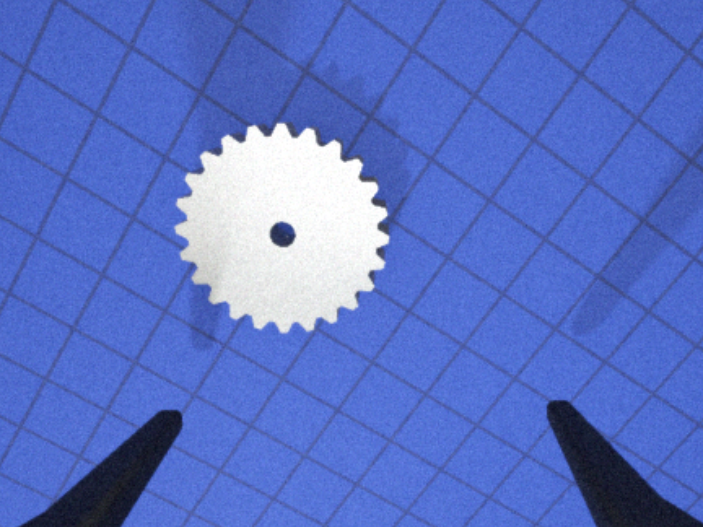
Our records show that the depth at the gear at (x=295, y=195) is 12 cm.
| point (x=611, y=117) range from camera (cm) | 12 |
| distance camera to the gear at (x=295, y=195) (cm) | 12 |
